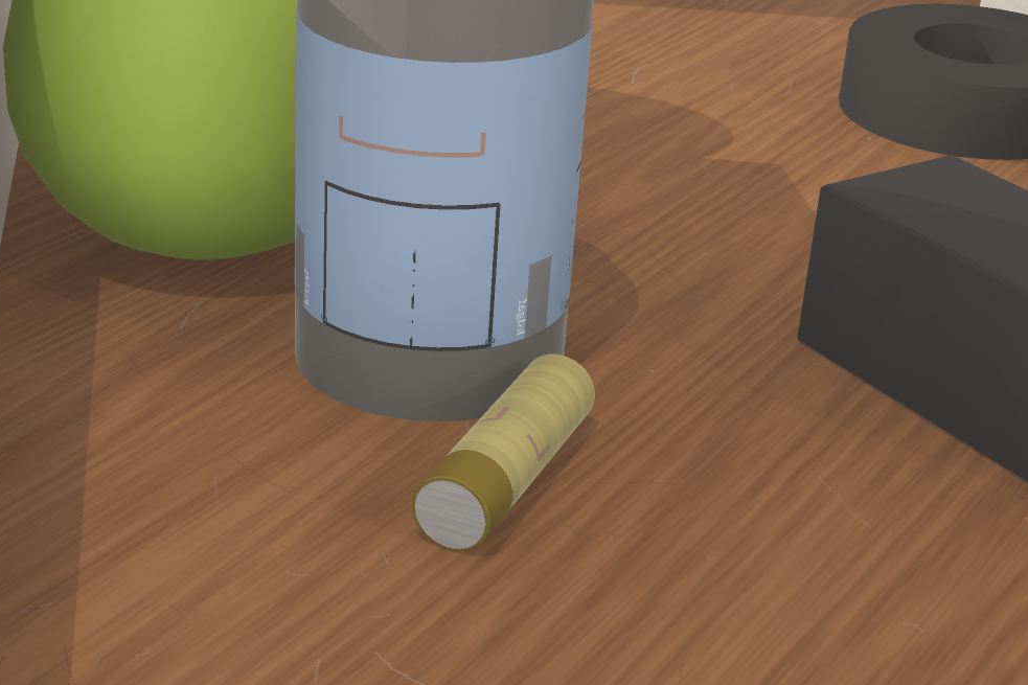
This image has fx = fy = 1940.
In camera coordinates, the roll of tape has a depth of 48 cm.
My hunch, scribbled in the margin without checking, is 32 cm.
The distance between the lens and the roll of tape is 48 cm.
